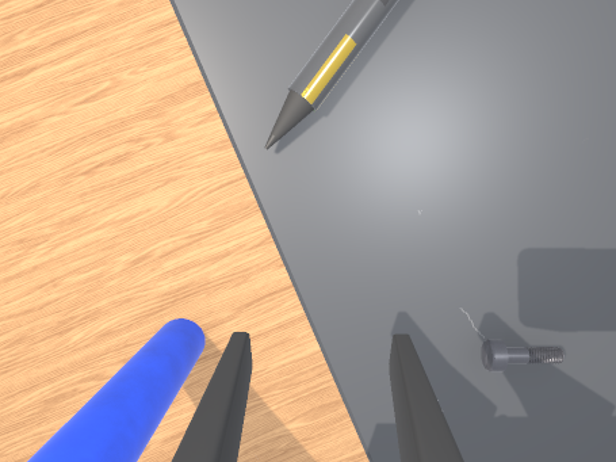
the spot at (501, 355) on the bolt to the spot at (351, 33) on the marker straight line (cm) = 15.6
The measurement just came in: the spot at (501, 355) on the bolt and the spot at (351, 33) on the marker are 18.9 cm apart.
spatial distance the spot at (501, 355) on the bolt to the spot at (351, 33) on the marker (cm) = 18.9
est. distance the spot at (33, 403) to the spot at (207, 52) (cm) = 114.1
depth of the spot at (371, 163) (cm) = 25.6
